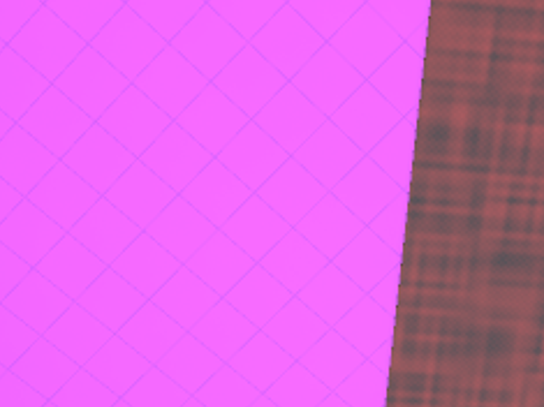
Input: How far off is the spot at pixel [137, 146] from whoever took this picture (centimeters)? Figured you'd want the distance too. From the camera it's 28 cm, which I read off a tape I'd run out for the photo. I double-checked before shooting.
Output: I'll go with the given 28 centimeters.
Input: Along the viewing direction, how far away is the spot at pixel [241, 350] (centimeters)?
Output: That's 29.8 centimeters.
